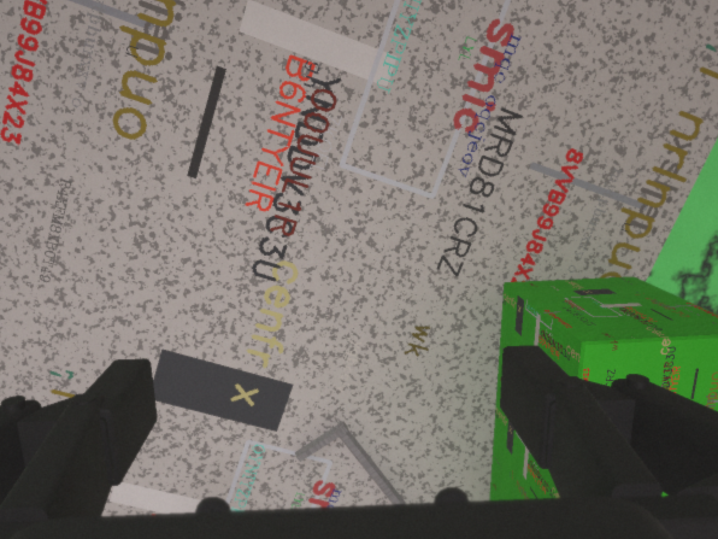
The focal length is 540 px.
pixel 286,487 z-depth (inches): 9.2
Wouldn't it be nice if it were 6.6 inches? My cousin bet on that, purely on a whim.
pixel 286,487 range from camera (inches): 9.2
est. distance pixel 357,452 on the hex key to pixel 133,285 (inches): 4.5
